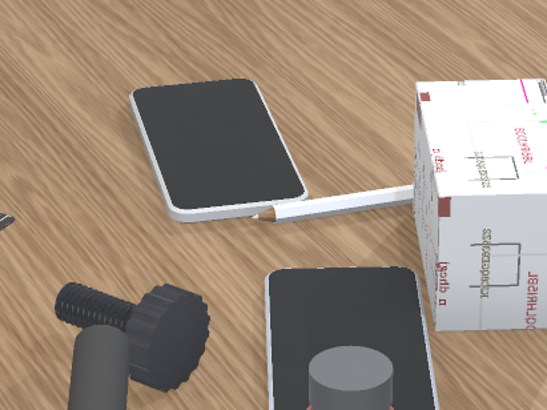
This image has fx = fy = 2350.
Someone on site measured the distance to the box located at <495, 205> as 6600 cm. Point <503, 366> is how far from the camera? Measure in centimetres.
Approximately 110.2 cm.
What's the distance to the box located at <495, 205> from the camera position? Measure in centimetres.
6600 cm can't be right. It looks like about 109.7 cm.
